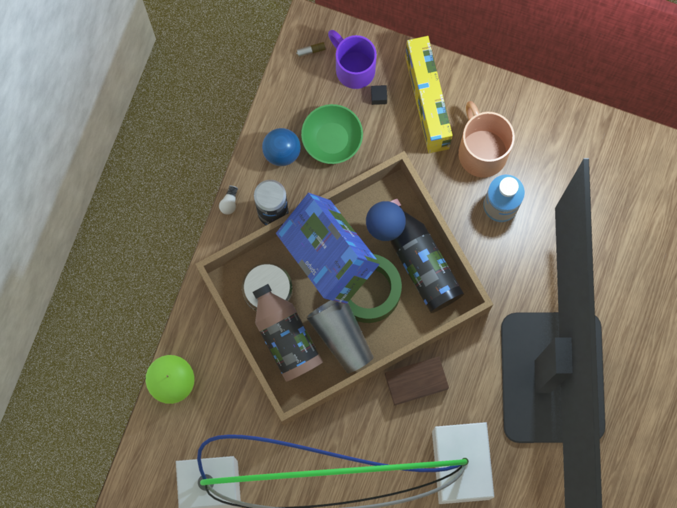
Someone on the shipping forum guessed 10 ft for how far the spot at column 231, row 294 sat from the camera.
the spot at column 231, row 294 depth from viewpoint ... 9.2 ft
